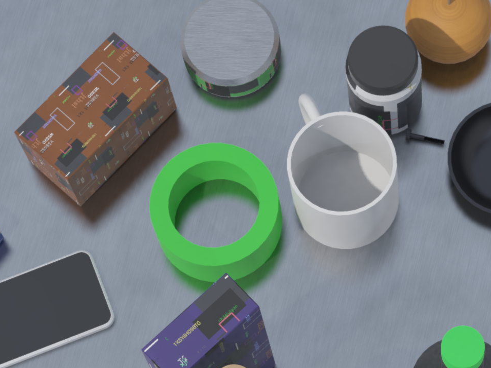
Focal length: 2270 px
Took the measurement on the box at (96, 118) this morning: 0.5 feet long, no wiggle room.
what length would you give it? 0.5 feet
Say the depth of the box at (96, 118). Approx. 7.2 feet
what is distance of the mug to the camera Approx. 7.3 feet
